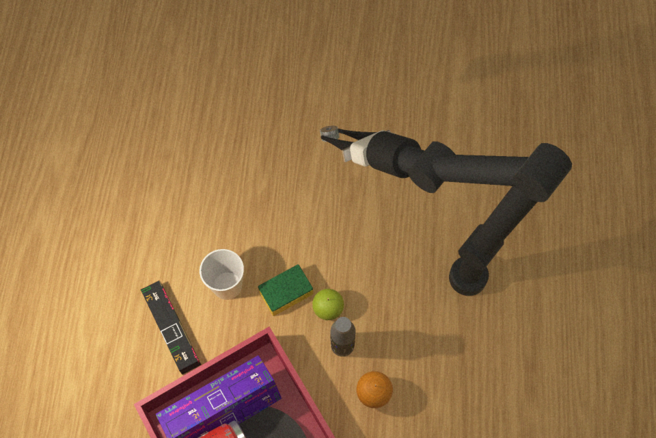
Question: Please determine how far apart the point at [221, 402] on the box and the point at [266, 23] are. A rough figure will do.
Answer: roughly 0.9 m

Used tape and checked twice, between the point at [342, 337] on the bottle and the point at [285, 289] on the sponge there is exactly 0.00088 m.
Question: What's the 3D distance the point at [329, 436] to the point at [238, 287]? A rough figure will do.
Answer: roughly 0.4 m

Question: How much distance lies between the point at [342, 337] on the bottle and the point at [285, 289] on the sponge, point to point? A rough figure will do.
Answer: It looks closer to 0.2 m, so I'd double-check that 0.00088 m.

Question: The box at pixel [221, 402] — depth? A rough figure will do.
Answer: roughly 1.6 m

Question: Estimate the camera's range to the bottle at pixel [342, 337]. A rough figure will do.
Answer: roughly 1.7 m

